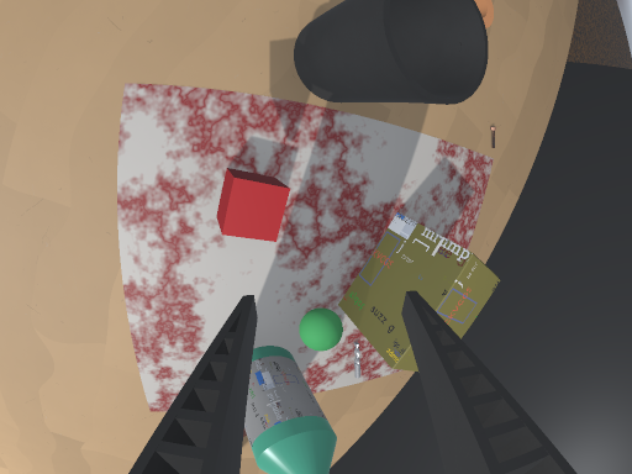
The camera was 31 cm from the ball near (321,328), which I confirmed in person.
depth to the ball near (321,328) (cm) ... 31
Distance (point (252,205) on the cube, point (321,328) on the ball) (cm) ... 16
